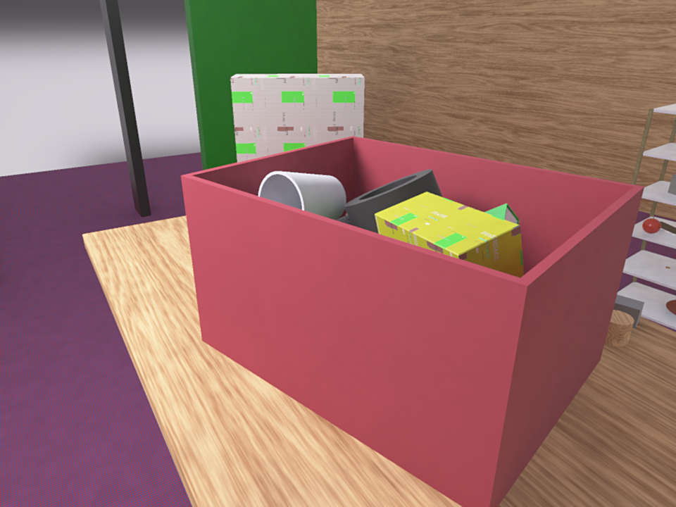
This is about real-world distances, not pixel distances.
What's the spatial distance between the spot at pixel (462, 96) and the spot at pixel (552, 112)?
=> Approximately 83 cm.
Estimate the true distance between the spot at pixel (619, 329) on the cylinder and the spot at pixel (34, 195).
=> They're about 412 cm apart.
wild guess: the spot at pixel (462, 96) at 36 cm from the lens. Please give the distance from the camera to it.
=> The spot at pixel (462, 96) sits about 437 cm away.
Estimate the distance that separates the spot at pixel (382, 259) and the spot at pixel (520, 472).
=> Around 24 cm, point to point.
